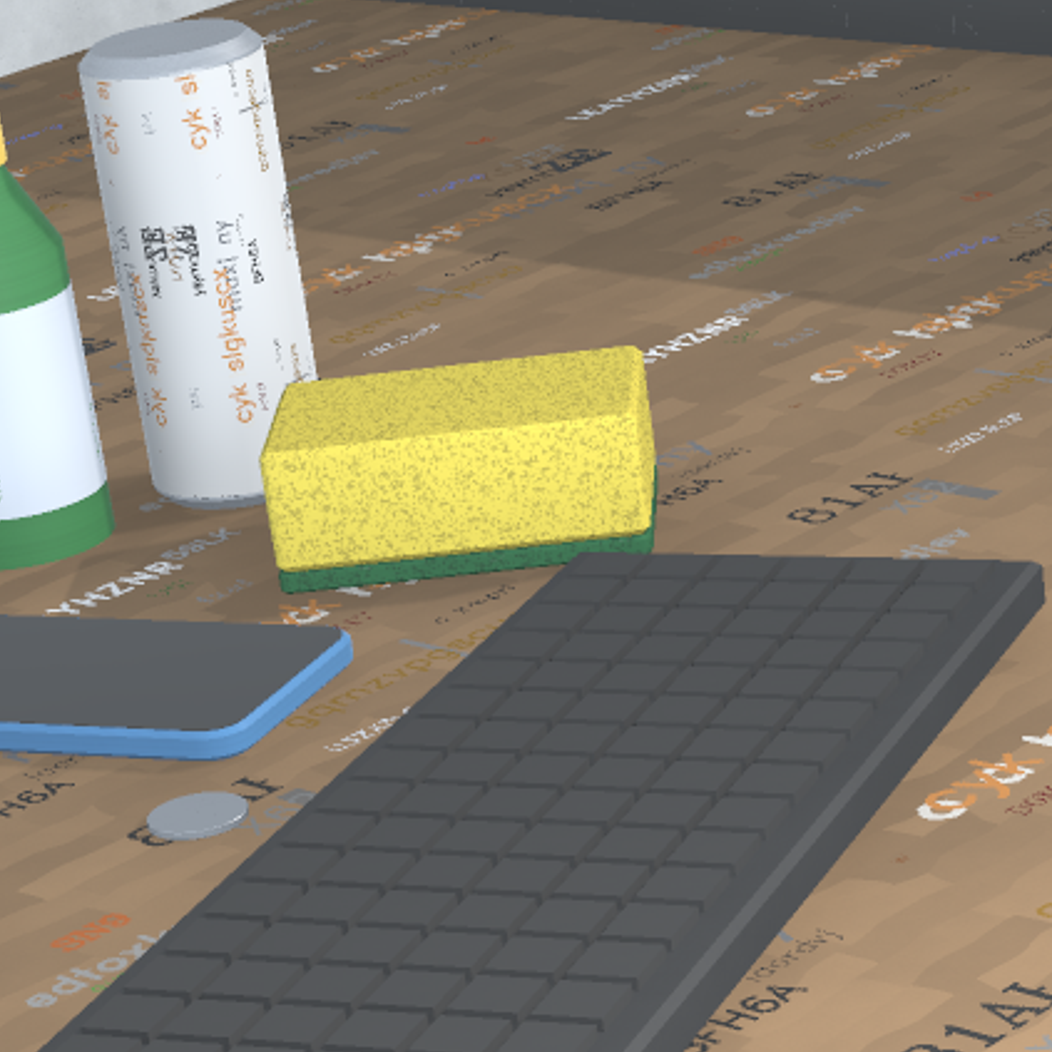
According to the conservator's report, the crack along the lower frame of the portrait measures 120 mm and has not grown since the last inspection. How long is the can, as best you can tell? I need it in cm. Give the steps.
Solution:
Distance ≈ 122.6 cm
Edges: (165, 22), (245, 506)
Size in pixels = √((245 - 165)² + (506 - 22)²) = 491 px
Focal length ≈ 4240 px
Real size = distance × size in pixels / focal length = 122.6 × 491 / 4240 = 14.2 cm
